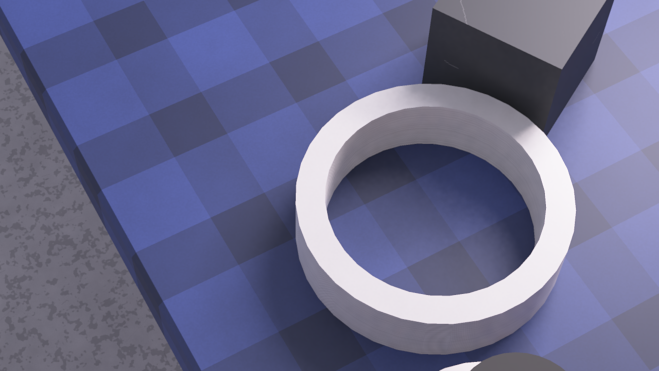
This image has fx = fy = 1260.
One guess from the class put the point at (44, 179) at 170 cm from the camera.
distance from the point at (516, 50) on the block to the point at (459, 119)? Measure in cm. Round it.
4

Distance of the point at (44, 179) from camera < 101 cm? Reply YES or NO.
NO

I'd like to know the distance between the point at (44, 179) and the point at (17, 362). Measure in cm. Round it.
23

